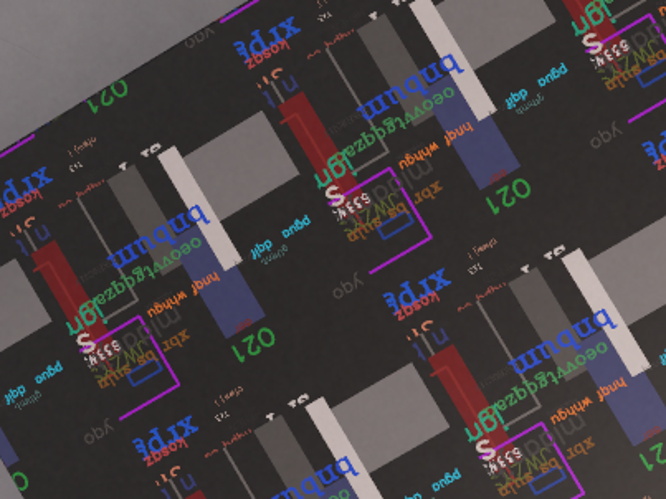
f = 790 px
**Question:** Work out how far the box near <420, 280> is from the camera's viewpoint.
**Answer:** Around 19.8 centimetres.

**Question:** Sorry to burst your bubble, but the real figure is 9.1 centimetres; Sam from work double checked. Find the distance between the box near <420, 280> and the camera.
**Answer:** 9.1 centimetres.

